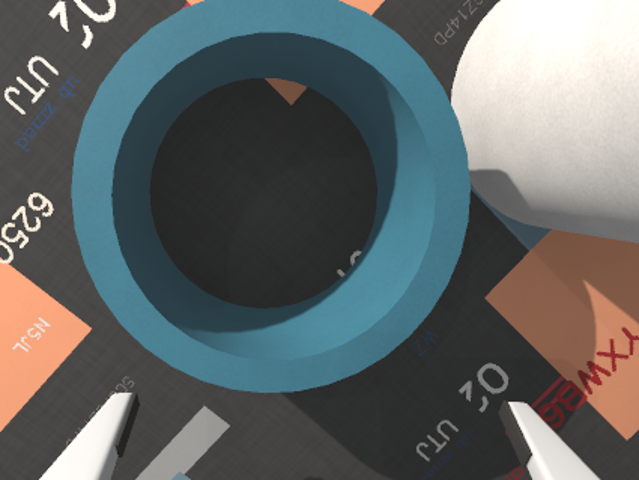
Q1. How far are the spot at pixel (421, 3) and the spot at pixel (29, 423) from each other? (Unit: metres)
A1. Roughly 0.192 m

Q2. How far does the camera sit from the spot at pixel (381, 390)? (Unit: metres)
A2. Roughly 0.174 m

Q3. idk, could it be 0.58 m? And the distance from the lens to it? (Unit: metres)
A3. Roughly 0.174 m

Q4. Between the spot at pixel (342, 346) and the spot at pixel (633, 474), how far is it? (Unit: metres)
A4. Roughly 0.163 m

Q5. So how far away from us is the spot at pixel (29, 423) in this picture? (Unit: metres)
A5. Roughly 0.153 m

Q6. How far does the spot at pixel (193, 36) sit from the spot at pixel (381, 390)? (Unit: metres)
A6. Roughly 0.132 m

